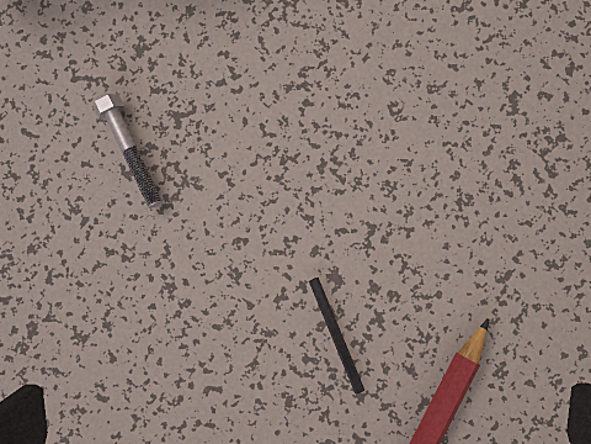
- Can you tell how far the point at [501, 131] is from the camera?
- Depth: 22.7 cm.
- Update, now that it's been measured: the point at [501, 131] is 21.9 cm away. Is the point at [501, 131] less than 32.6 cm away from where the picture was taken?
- yes
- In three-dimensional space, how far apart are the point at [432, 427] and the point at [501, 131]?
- Straight line: 10.6 cm.
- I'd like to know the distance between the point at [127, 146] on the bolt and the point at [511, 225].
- It comes to 13.9 cm.
